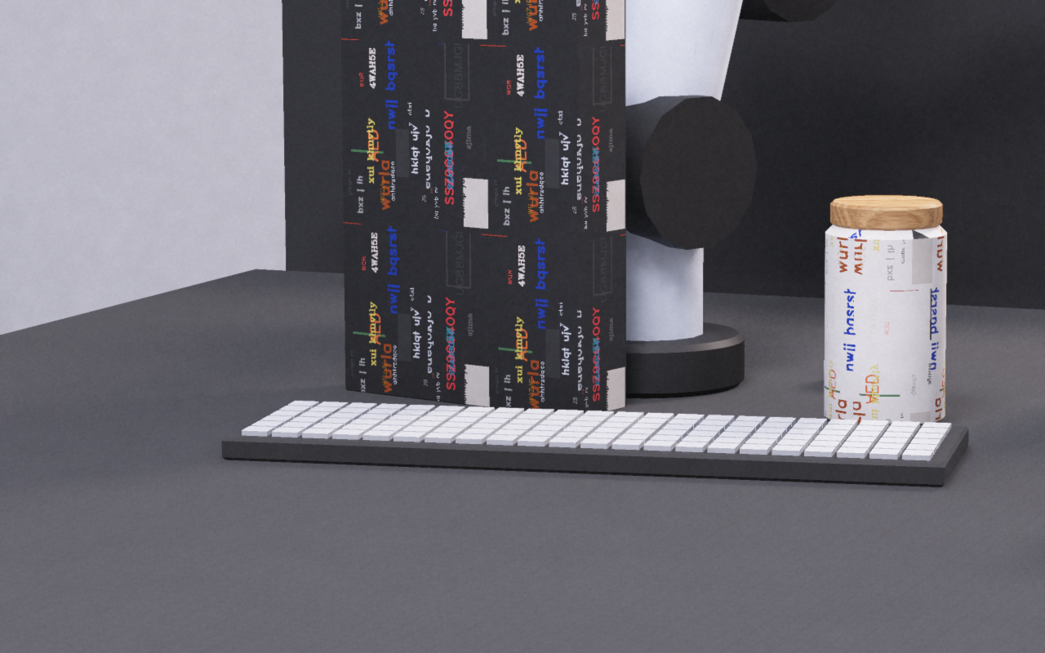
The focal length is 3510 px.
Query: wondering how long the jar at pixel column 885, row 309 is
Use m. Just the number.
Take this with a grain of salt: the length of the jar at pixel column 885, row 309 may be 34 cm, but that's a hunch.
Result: 0.14
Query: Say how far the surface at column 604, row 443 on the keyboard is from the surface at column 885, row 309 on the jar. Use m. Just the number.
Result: 0.22
